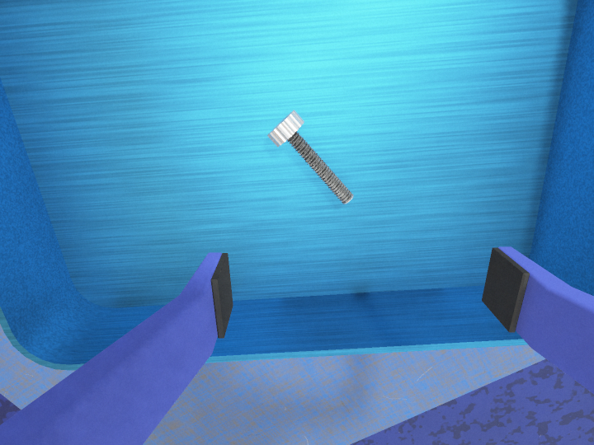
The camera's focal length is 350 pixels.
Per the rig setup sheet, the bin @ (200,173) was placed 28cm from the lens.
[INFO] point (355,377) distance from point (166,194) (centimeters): 25.7
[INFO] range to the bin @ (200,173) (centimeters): 28
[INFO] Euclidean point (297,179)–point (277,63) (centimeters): 8.6
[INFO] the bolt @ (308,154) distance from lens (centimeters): 25.8
